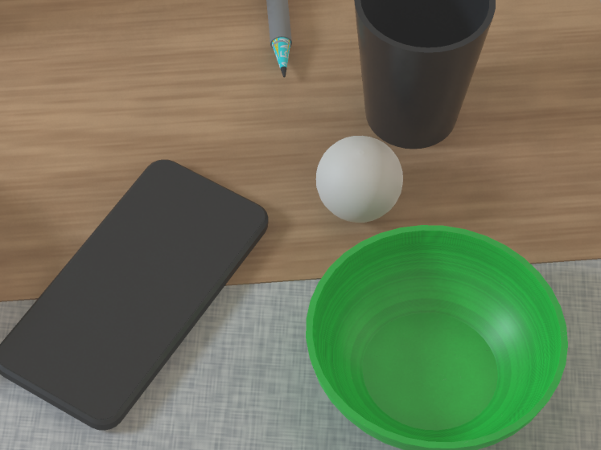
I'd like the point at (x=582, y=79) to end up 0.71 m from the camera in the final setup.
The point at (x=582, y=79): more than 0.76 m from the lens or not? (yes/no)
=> Yes
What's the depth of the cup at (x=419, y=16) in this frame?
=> 0.86 m
